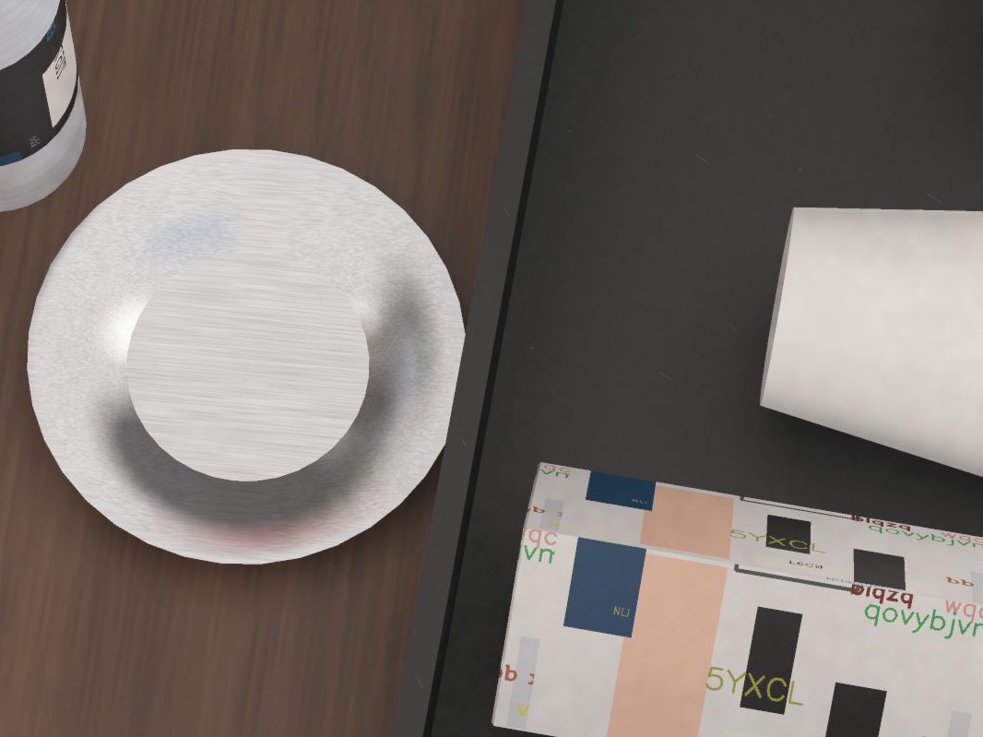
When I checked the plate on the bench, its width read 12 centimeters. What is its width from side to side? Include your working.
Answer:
Real size = 12.0 cm (from the question)
No estimate is needed, so the answer is 12.0 cm.
